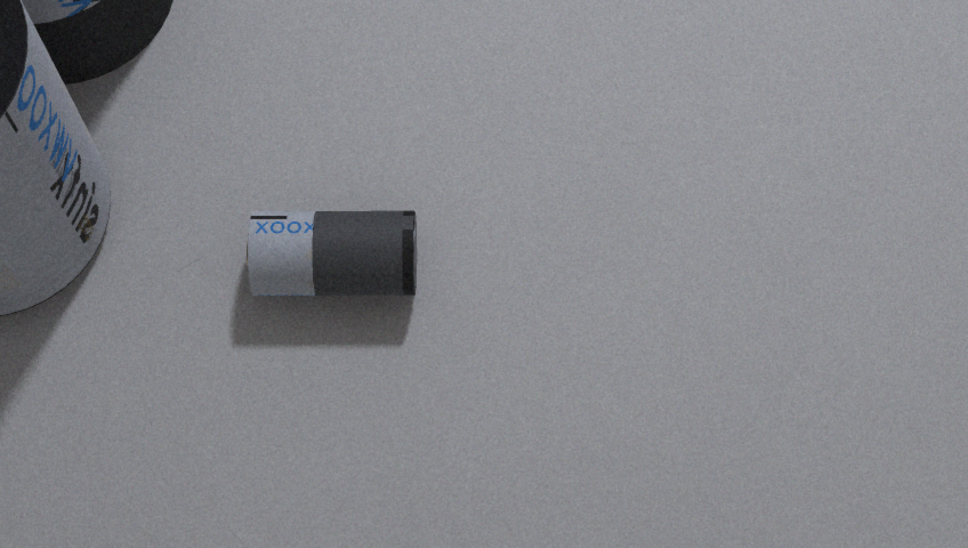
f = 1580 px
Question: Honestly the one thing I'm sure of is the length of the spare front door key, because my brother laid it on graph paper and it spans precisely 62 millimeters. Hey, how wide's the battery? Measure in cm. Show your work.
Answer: Distance from the camera ≈ 47.9 cm
Endpoints: (331, 211), (331, 295)
Span in pixels = 295 − 211 = 84 px
True span = distance from the camera × span in pixels / focal length = 47.9 × 84 / 1580 = 2.5 cm
